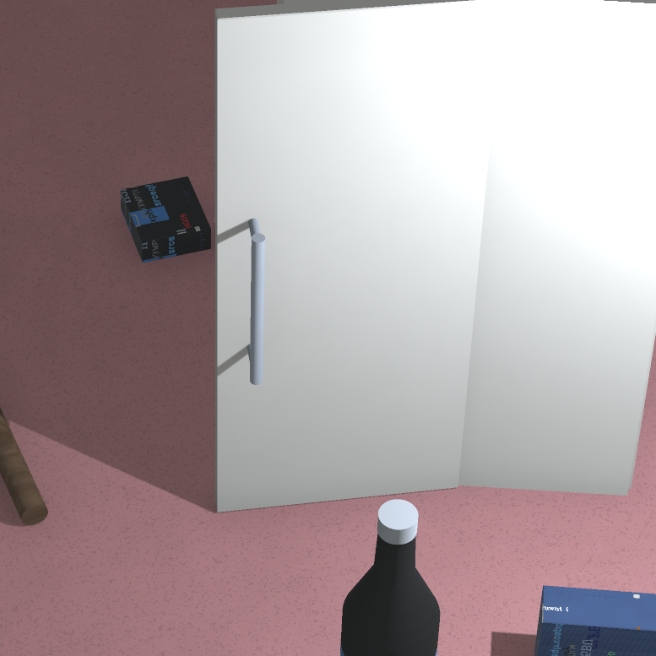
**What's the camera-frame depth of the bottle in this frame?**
1.99 m

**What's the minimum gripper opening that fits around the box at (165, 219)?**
0.08 m

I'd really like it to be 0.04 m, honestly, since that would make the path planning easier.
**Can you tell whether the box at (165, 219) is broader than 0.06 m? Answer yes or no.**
yes

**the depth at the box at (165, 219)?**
2.58 m

